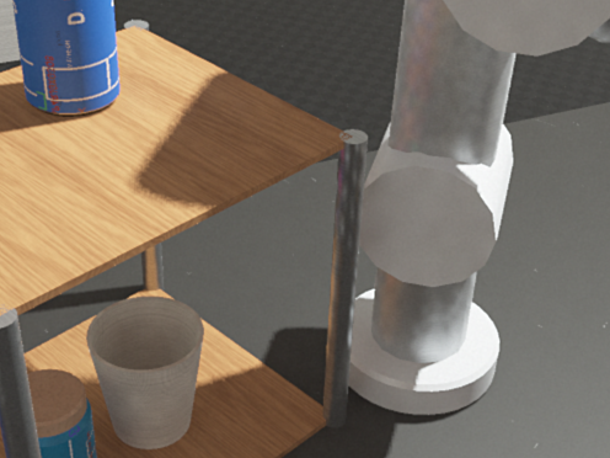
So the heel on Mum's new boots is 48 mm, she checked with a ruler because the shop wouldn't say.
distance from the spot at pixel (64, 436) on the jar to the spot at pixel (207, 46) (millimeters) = 2641
